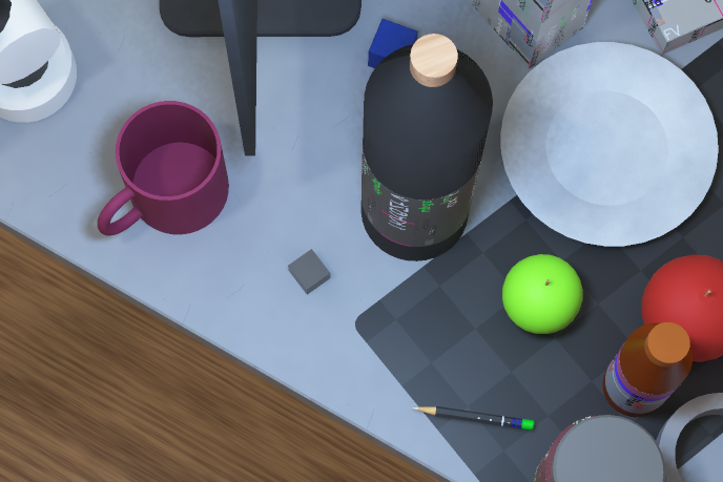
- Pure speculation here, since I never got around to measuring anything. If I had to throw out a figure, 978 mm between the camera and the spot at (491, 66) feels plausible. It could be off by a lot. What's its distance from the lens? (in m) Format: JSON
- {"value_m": 1.395}
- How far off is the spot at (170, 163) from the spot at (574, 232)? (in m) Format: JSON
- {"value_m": 0.334}
